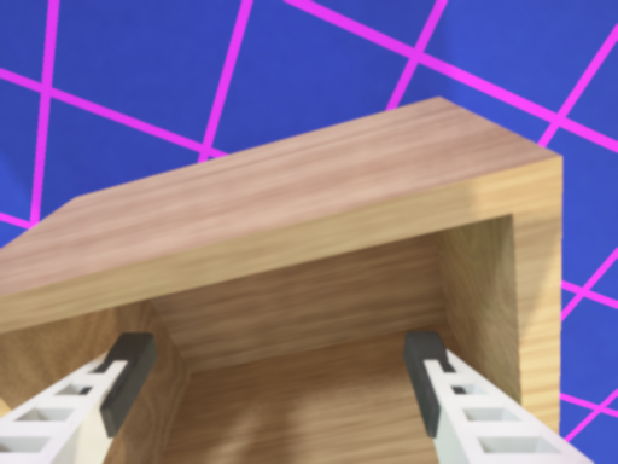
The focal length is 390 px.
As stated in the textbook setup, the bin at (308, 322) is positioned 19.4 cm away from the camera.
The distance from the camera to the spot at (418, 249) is 17.5 cm.
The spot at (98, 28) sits 14 cm from the camera.
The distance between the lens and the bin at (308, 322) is 19.4 cm.
